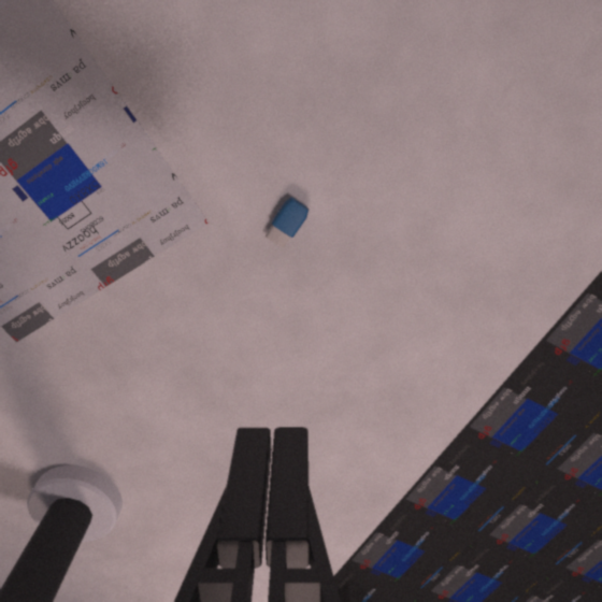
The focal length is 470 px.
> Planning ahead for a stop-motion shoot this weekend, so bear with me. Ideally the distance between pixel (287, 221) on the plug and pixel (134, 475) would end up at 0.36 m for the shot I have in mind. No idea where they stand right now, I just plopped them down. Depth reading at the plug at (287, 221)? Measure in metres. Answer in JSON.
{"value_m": 0.359}
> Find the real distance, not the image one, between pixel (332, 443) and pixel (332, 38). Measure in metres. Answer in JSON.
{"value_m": 0.348}
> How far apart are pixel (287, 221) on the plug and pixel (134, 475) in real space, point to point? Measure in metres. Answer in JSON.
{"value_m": 0.314}
